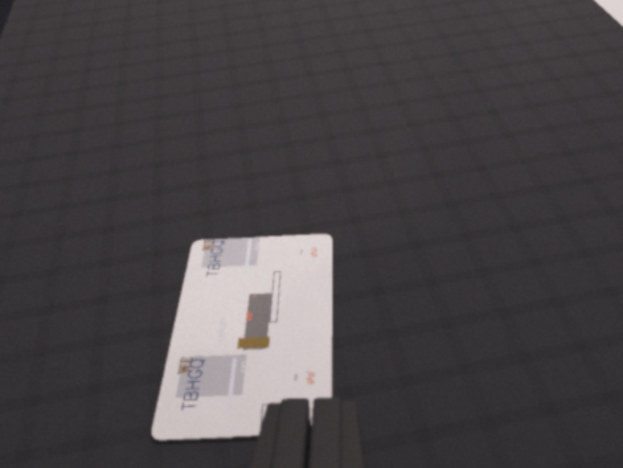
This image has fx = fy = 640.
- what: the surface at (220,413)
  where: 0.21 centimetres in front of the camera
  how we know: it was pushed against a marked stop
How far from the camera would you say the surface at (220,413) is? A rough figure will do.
About 19 centimetres, going by the photo. Is 0.21 centimetres a typo?
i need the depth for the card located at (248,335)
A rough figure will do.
22 centimetres.
